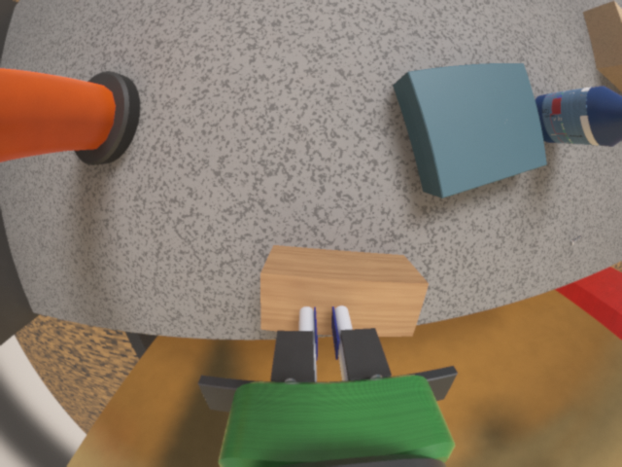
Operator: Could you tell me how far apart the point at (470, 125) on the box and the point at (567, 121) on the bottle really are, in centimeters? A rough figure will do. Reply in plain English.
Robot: ~11cm
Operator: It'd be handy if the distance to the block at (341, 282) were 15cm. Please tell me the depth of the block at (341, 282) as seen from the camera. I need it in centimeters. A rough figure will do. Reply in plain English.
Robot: 16cm from the camera.
